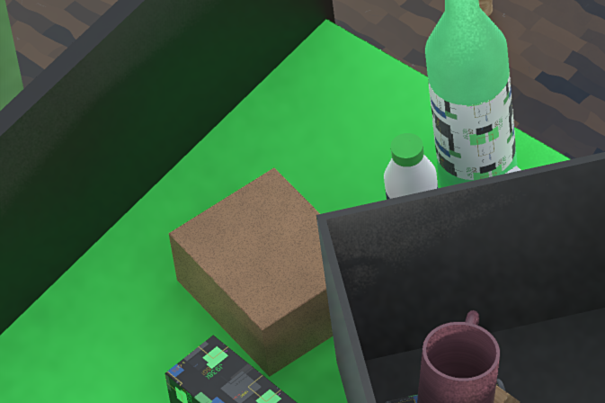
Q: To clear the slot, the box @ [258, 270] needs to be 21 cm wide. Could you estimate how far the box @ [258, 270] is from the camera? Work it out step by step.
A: Actual span: about 12.8 cm
Endpoints: (207, 312), (319, 240)
Span in the image = sqrt((319 - 207)^2 + (312 - 240)^2) = 133 px
Focal length: about 4860 px
Distance = focal length * actual span / span in the image = 4860 * 12.8 / 133 = 467.7 cm
